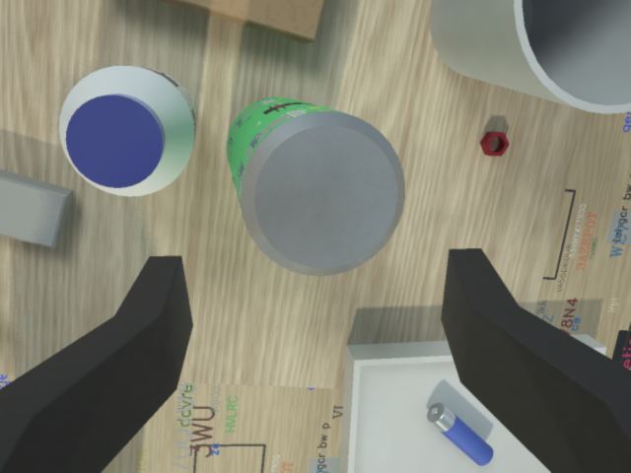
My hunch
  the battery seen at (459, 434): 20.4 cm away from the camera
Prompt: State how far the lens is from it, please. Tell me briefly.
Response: 35.5 cm.

